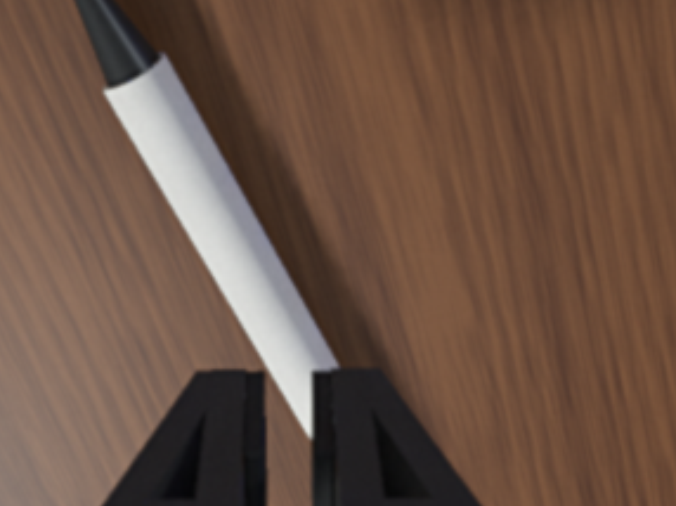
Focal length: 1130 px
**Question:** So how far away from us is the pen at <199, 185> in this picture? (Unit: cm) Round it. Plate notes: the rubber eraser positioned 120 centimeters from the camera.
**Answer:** 13 centimeters.

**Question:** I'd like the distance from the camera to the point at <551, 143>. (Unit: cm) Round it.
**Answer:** 14 centimeters.

